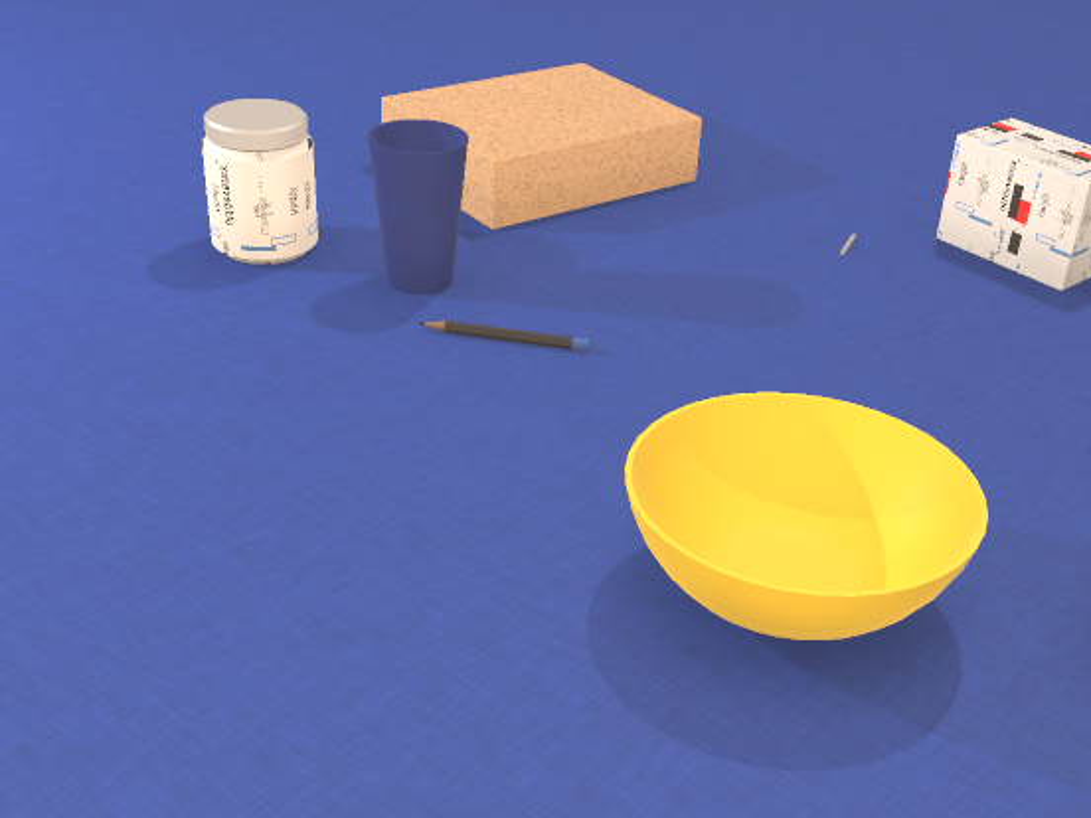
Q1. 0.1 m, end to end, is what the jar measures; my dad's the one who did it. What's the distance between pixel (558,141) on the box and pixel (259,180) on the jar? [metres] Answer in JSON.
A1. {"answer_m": 0.213}

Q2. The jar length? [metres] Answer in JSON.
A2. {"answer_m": 0.1}

